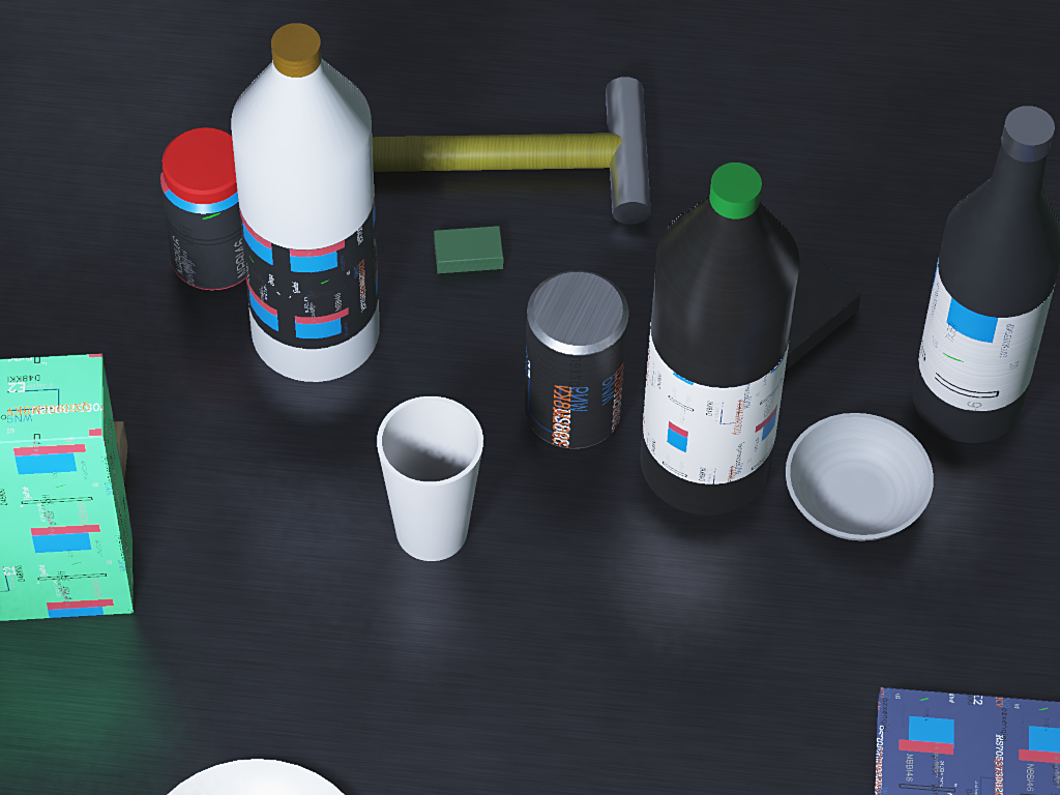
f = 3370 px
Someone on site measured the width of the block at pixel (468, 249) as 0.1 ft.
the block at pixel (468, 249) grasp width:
0.1 ft
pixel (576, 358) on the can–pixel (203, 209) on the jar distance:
0.9 ft
